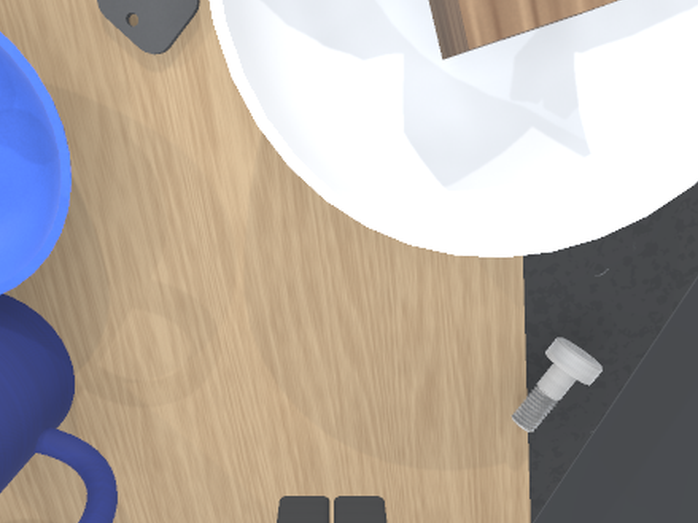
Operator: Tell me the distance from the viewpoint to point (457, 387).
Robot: Approximately 22.9 cm.
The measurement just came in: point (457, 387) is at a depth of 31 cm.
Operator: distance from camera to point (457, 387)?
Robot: 31 cm.
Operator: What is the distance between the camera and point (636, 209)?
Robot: Approximately 21.1 cm.
